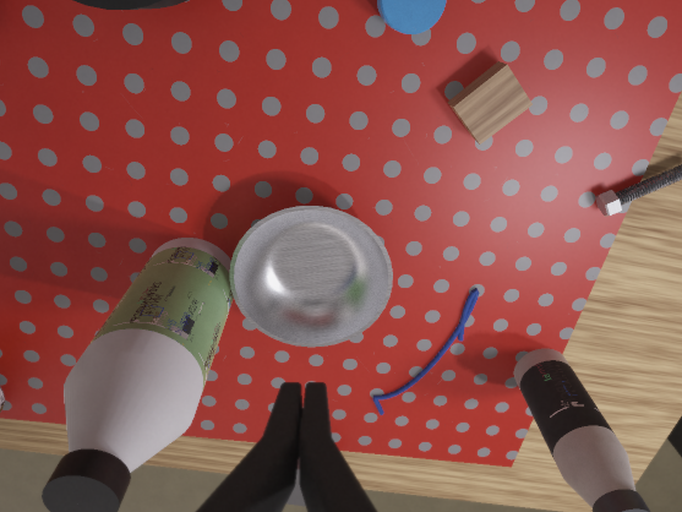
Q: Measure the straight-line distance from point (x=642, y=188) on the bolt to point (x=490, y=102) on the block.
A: approximately 12.5 cm
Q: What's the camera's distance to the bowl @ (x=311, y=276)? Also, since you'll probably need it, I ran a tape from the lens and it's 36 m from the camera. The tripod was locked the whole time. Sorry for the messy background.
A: I think there's been a mix-up: it looks like 36.1 cm, not 36 m.
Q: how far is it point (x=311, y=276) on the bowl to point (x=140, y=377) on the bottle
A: approximately 15.3 cm
